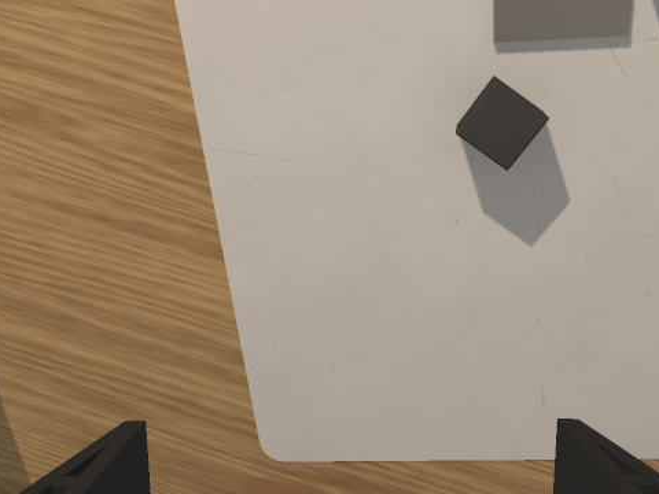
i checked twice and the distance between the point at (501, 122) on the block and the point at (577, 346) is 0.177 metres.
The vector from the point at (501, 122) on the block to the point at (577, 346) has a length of 0.177 metres.
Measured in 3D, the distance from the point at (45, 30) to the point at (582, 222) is 0.389 metres.
